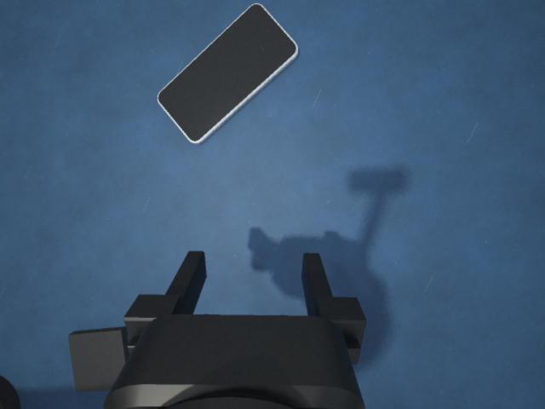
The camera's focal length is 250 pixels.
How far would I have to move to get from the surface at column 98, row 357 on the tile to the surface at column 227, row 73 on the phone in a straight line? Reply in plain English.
Going straight from the surface at column 98, row 357 on the tile to the surface at column 227, row 73 on the phone covers 36.7 cm.

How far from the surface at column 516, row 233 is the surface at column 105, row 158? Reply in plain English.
Between the surface at column 105, row 158 and the surface at column 516, row 233, the distance is 46.6 cm.

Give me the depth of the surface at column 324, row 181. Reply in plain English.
The distance from the camera to the surface at column 324, row 181 is 28 cm.

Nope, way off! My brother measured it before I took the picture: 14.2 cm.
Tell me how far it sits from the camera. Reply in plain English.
The camera is separated from the surface at column 324, row 181 by 14.2 cm.

